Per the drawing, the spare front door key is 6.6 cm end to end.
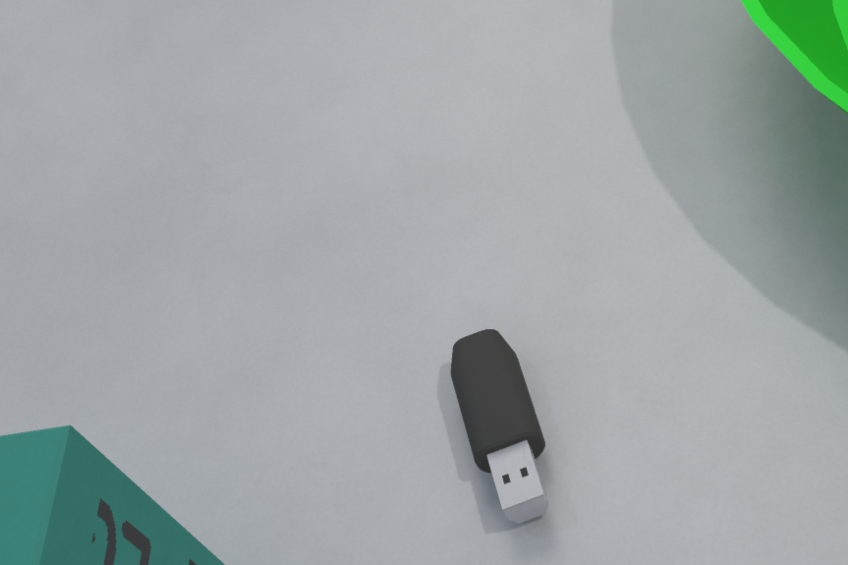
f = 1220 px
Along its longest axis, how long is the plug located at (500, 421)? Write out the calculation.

Depth ≈ 23.4 cm
Edges: (471, 334), (531, 518)
Size in pixels = √((531 − 471)² + (518 − 334)²) = 194 px
Physical size = depth × size in pixels ÷ focal length = 23.4 × 194 ÷ 1220 = 3.7 cm
